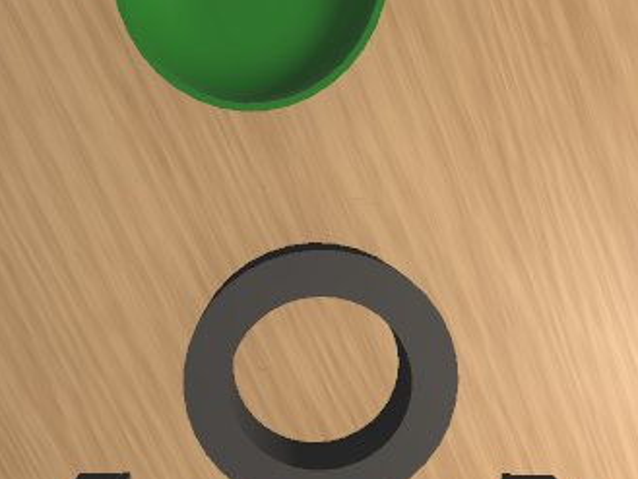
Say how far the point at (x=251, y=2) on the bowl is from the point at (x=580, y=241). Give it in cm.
approximately 17.4 cm

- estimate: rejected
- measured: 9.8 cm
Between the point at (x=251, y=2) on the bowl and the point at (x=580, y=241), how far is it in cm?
9.8 cm

